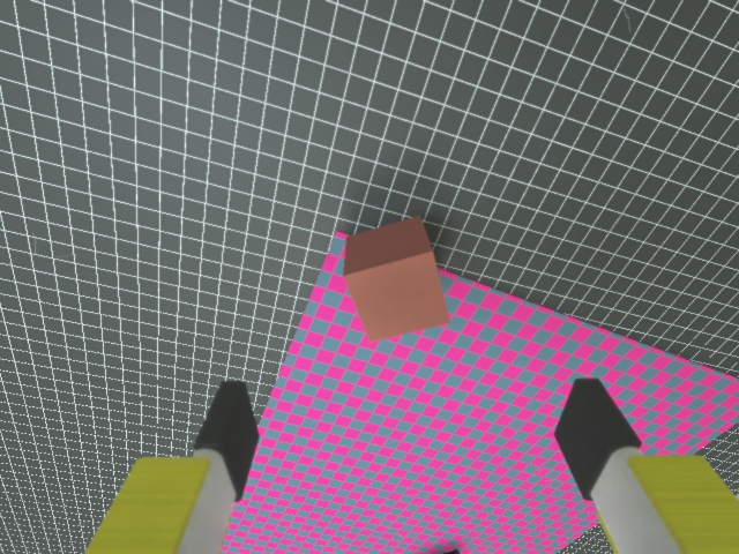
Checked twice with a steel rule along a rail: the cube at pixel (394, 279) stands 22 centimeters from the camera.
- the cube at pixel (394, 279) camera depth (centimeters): 22
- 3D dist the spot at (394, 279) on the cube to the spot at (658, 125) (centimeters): 19
